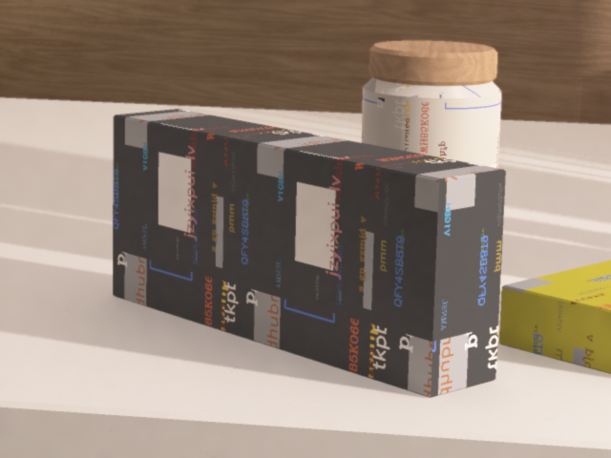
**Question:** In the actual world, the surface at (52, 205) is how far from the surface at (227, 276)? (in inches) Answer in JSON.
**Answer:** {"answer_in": 11.8}

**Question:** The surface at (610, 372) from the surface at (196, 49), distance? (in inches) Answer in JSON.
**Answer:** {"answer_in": 126.2}

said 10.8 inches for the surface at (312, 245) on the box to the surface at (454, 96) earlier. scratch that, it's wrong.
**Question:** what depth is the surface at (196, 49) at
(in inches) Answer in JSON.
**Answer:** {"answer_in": 151.9}

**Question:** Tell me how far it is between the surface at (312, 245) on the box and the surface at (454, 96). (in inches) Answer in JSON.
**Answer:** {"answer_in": 4.8}

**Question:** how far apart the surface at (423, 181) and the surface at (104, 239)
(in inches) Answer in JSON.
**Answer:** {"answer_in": 12.6}

